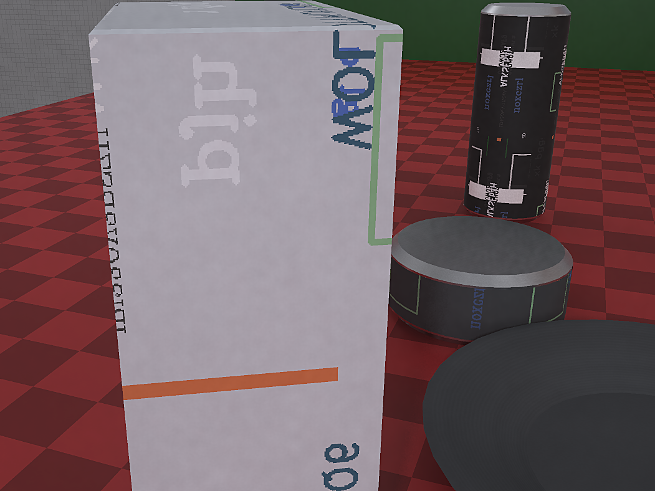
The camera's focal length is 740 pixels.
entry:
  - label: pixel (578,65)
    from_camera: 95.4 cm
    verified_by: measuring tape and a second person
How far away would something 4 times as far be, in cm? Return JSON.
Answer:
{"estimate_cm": 381.6}
